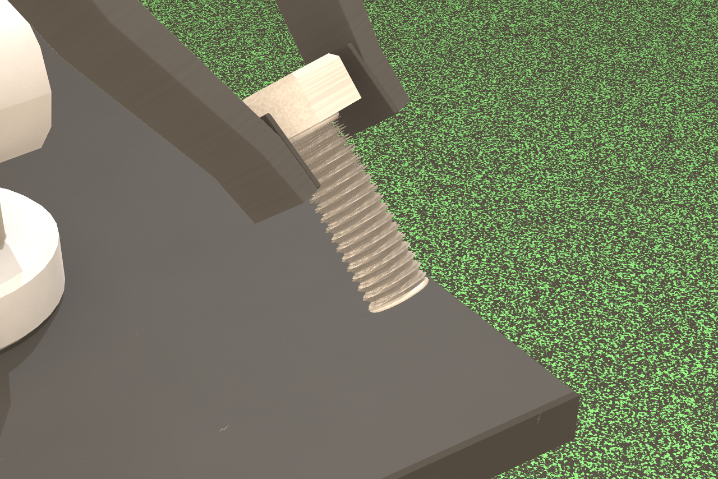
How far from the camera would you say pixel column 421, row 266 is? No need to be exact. 235cm
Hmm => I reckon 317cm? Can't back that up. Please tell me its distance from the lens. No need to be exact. 235cm
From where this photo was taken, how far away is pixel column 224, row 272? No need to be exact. 71cm
